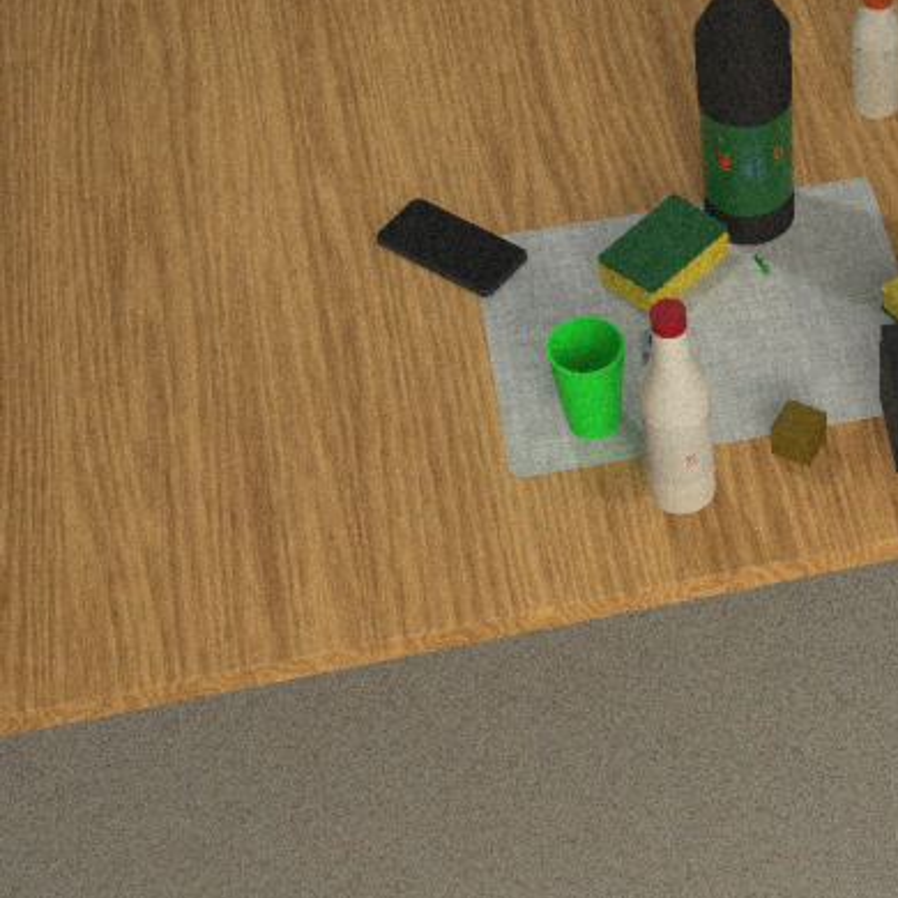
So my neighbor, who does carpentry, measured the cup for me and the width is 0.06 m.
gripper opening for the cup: 0.06 m
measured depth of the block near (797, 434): 2.09 m
